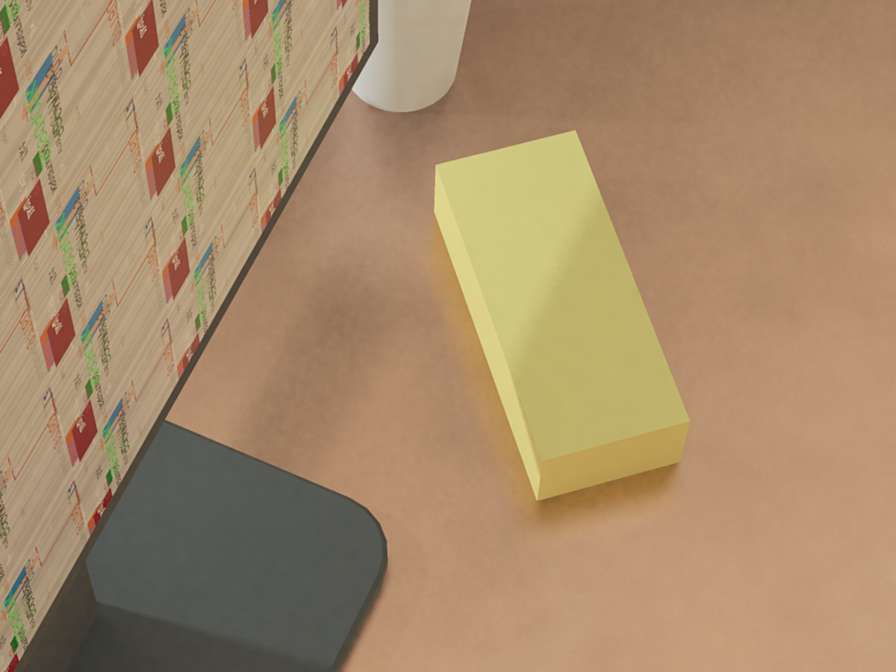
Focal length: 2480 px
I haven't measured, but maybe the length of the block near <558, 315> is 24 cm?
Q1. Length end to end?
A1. 14 cm

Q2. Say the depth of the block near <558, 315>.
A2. 97 cm

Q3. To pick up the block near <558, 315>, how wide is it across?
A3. 7 cm

